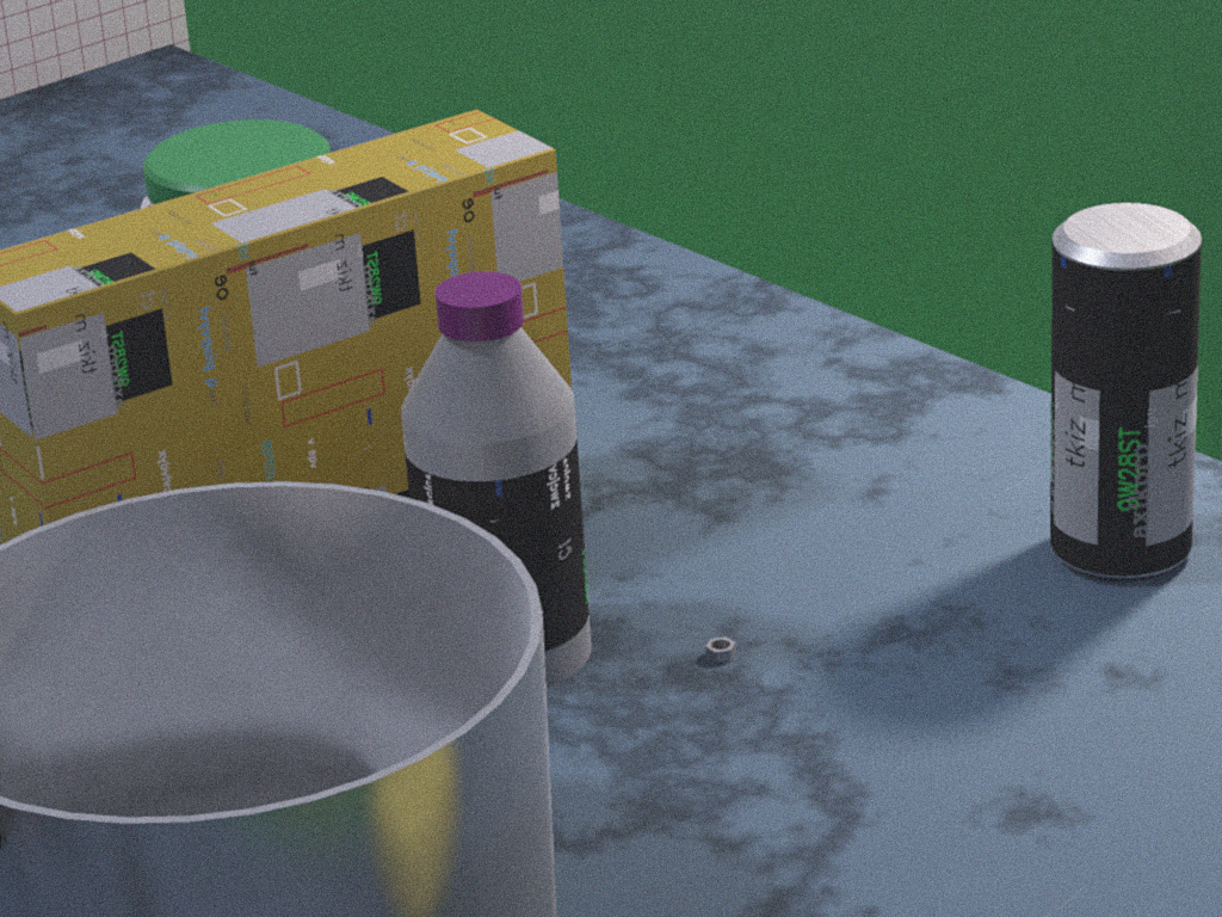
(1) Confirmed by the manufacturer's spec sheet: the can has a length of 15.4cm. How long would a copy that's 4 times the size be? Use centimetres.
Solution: 61.6cm
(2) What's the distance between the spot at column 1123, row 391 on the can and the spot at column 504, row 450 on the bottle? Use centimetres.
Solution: About 25.1cm
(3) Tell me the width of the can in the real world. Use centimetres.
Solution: About 5.7cm
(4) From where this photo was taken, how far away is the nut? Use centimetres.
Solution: About 127.2cm
